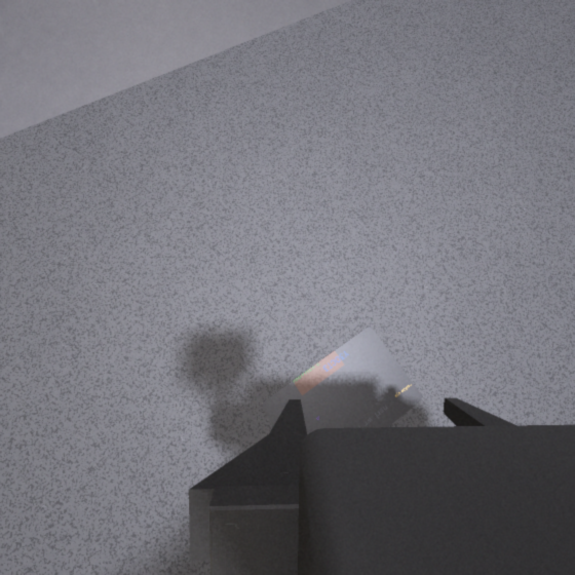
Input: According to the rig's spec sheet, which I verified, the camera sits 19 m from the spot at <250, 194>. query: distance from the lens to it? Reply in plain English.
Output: Roughly 19 cm. The 19 m figure must have the wrong number or unit.
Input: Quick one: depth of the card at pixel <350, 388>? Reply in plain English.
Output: 16 cm.
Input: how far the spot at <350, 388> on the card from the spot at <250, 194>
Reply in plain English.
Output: Around 15 cm, point to point.
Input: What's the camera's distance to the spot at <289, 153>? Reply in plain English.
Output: I'd estimate 20 cm.
